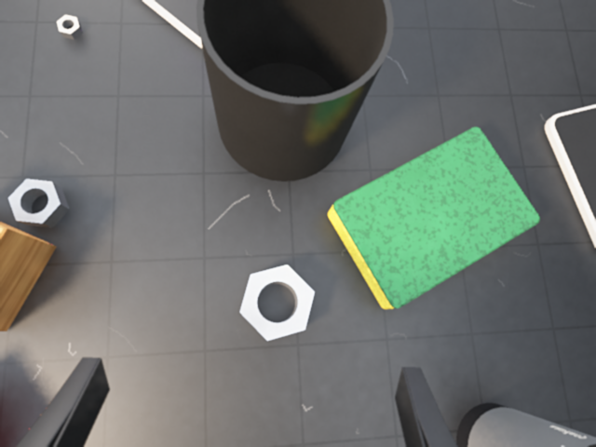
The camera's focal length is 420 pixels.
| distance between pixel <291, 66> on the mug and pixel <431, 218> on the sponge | 14.4 centimetres. |
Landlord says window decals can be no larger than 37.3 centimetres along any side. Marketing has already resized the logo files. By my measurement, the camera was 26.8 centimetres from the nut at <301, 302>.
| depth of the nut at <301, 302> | 26.8 centimetres. |
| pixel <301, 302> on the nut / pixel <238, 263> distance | 5.4 centimetres. |
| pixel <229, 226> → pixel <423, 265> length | 13.4 centimetres. |
